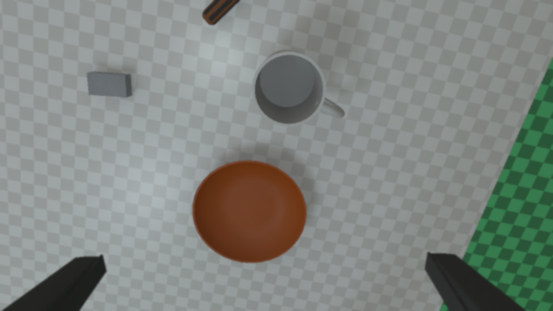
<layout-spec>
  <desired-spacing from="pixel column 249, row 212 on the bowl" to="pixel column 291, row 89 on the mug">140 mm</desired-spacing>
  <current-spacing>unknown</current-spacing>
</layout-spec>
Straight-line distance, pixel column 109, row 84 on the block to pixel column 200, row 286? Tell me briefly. I'd say 338 mm.
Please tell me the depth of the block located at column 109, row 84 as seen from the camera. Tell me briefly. It's 445 mm away.
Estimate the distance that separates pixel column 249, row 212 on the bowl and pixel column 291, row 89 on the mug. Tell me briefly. Somewhere around 190 mm.
